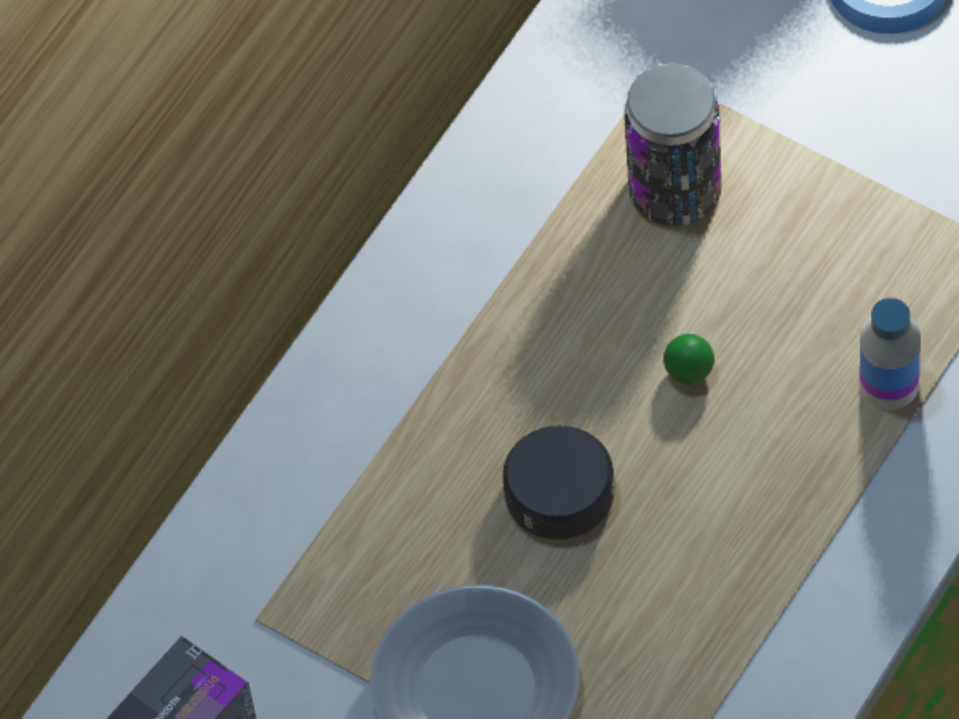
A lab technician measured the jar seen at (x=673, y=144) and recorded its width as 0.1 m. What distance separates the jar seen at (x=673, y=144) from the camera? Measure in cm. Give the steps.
Physical span ≈ 10.0 cm (your figure)
Opposite edges: (627, 147), (720, 141)
Span in the image = √((720 - 627)² + (147 - 141)²) = 93 px
Focal length ≈ 5170 px
Distance = focal length × physical span / span in the image = 5170 × 10.0 / 93 = 555.9 cm
